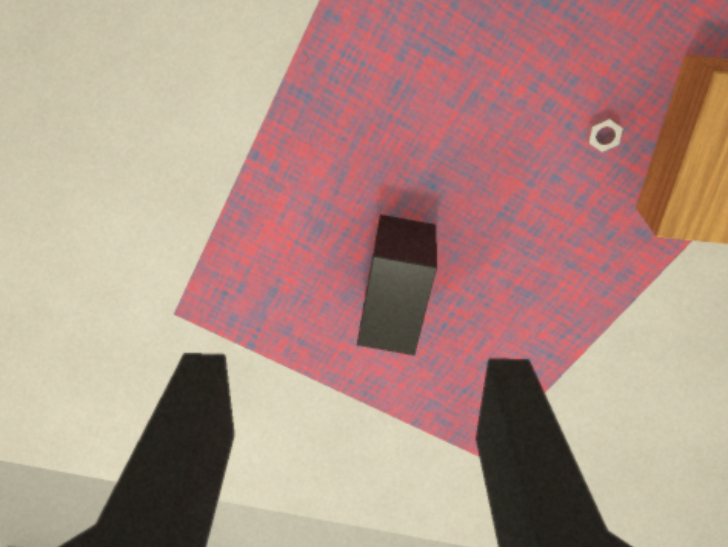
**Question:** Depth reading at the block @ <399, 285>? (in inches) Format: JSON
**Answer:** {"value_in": 10.4}

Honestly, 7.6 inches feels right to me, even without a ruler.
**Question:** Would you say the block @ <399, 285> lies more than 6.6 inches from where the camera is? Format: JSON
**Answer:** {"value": true}

